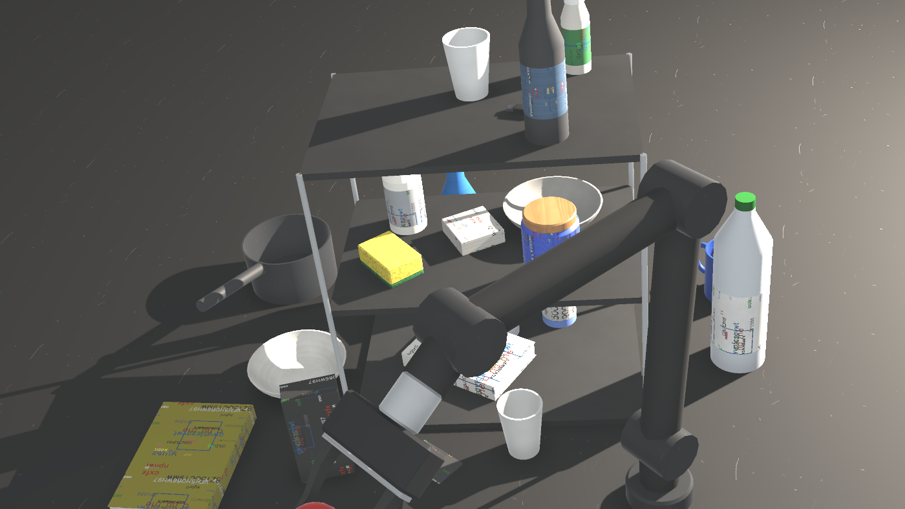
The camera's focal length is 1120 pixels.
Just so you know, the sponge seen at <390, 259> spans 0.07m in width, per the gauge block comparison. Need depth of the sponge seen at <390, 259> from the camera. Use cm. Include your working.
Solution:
True size ≈ 7.0 cm (as stated)
Edge pixels: (376, 276), (404, 242)
Apparent size = √((404 - 376)² + (276 - 242)²) = 44 px
Depth = focal length × true size / apparent size = 1120 × 7.0 / 44 = 178.2 cm
